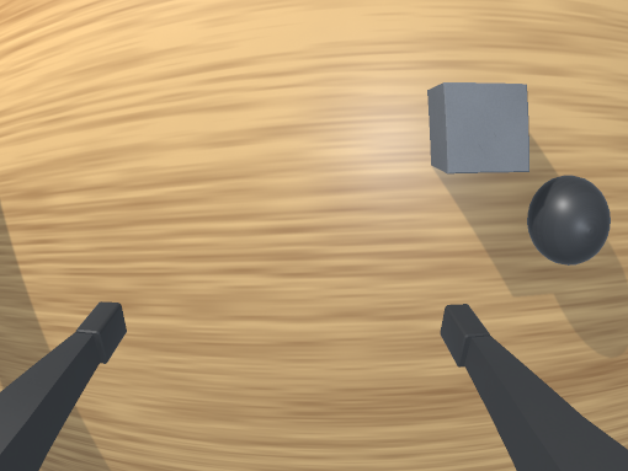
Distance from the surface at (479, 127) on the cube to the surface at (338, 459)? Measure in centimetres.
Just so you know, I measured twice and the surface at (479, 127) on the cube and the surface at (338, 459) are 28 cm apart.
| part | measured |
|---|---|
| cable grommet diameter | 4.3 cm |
28 cm
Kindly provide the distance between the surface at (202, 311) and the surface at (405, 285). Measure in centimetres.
14.4 cm
